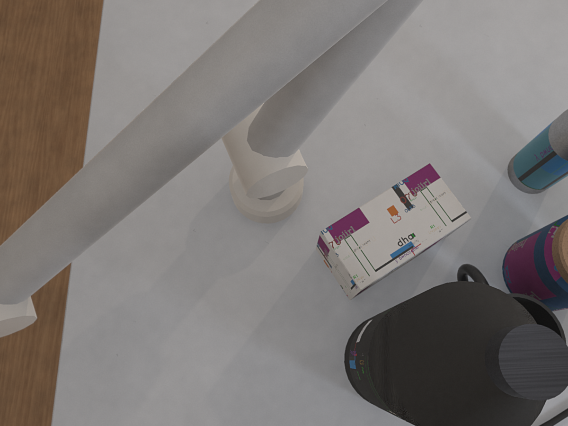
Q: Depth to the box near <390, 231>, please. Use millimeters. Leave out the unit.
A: 470
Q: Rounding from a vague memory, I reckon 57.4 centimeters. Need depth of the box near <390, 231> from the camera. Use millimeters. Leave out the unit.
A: 470
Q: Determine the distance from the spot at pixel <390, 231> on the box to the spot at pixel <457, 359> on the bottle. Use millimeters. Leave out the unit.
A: 227
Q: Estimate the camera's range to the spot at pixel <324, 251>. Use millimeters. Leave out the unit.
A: 506
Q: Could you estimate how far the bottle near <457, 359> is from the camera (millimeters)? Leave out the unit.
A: 250
